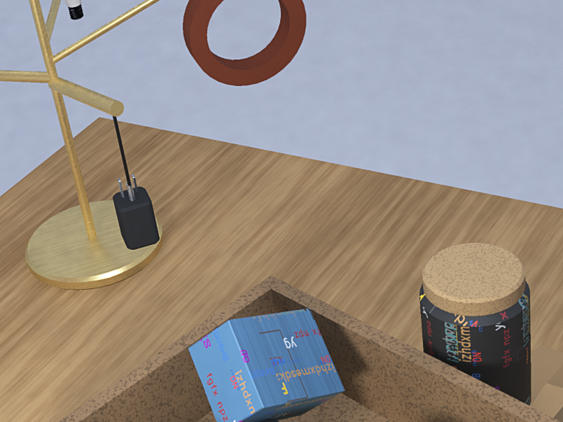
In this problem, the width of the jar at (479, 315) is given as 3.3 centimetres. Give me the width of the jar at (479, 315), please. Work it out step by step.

Real size = 3.3 cm (given)
So the width is 3.3 cm.
